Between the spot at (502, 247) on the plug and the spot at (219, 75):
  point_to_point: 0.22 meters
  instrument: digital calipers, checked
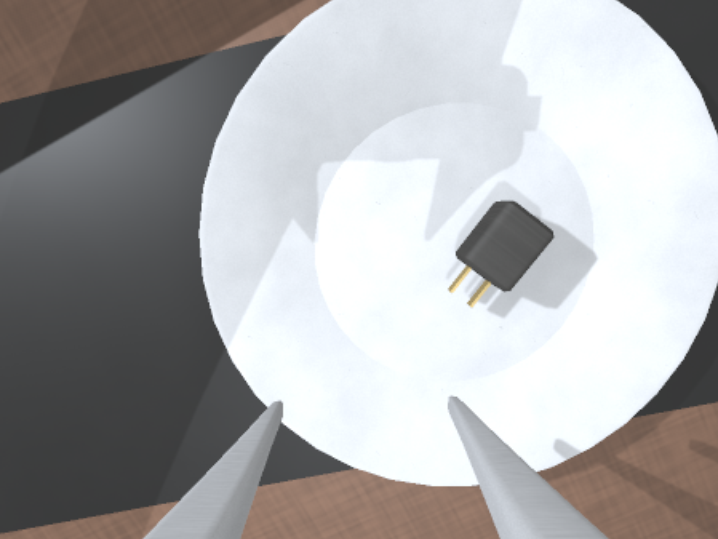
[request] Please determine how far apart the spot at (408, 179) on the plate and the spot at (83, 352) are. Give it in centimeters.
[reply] 28 cm
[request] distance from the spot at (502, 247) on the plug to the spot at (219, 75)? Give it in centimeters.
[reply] 22 cm
